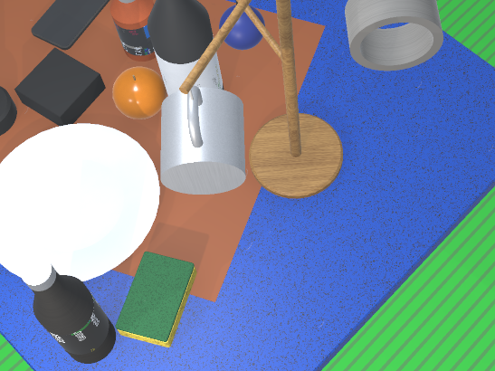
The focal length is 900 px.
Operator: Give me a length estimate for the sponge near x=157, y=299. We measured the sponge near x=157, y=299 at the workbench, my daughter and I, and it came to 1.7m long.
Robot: Roughly 0.102m. The 1.7m figure must have the wrong number or unit.
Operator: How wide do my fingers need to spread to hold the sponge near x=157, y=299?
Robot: 0.071m
